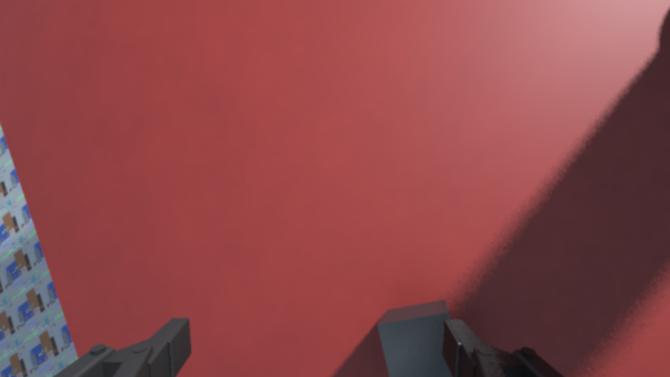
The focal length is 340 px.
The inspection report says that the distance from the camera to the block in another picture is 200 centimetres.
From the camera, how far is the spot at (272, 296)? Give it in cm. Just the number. 27
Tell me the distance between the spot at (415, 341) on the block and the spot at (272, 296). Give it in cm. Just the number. 12
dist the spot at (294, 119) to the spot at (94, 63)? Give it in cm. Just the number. 24
